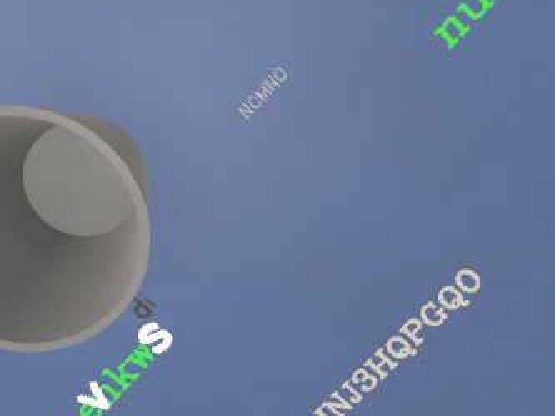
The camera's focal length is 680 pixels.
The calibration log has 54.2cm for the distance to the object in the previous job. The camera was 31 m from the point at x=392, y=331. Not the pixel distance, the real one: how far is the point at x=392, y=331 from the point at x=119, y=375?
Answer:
Around 12.8cm.
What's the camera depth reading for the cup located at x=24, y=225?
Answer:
Around 27.3cm.
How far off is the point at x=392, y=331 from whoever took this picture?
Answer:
Roughly 31.3cm. The 31 m figure must have the wrong number or unit.
